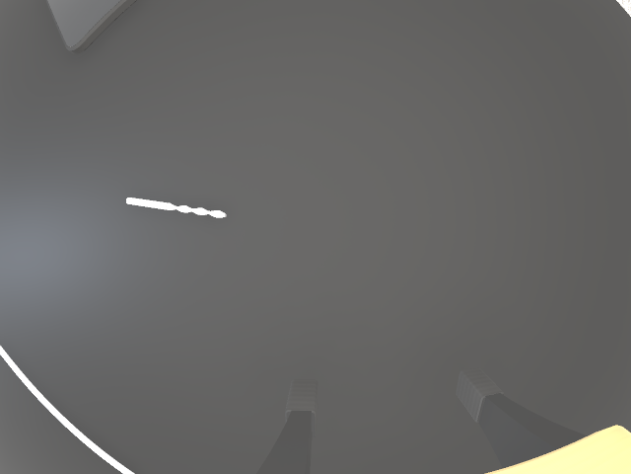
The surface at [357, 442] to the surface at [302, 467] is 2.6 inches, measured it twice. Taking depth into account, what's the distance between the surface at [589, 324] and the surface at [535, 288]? About 1.6 inches.
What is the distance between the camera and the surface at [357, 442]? About 3.7 inches.
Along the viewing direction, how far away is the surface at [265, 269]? About 3.5 inches.
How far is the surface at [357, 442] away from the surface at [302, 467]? 2.6 inches.
